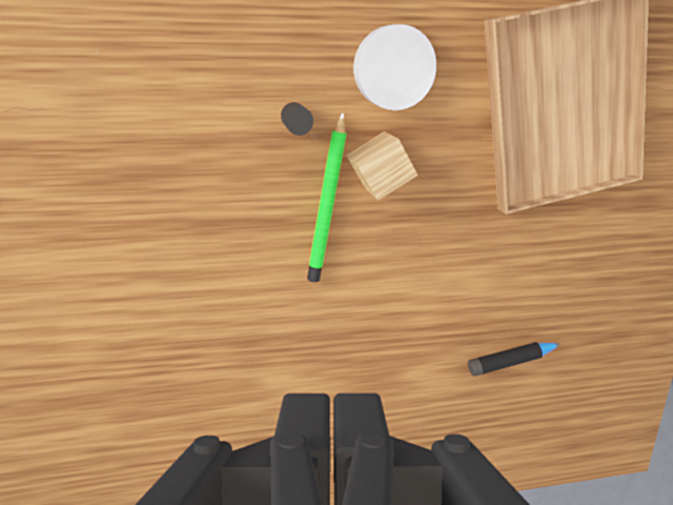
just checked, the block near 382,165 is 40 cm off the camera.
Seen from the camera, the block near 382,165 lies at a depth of 40 cm.
